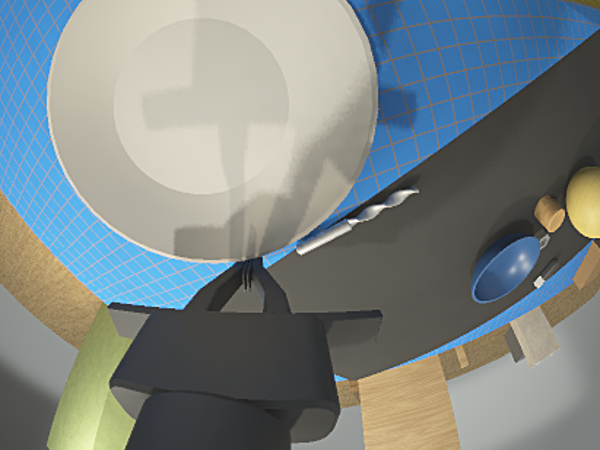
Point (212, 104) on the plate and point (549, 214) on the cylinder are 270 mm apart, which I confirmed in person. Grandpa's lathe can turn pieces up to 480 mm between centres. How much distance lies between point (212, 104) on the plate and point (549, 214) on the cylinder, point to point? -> 270 mm
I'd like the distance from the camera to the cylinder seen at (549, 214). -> 142 mm
